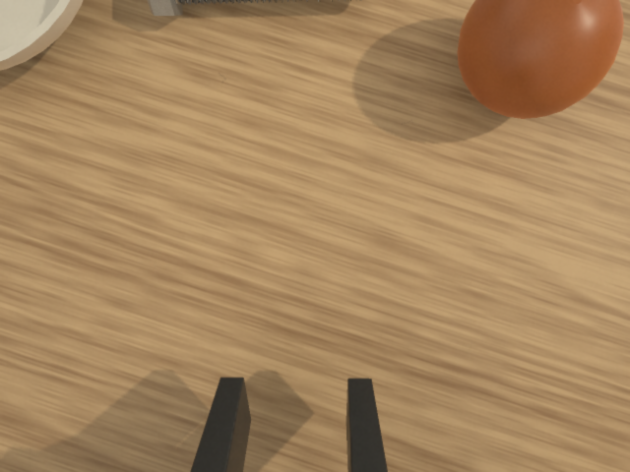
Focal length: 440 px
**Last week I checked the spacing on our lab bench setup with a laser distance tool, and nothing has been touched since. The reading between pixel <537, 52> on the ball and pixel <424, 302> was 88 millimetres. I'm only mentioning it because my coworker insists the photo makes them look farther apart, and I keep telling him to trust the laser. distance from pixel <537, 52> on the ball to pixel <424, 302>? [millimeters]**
88 millimetres.

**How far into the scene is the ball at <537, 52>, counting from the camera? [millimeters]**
125 millimetres.

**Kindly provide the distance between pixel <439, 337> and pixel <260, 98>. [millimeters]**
111 millimetres.

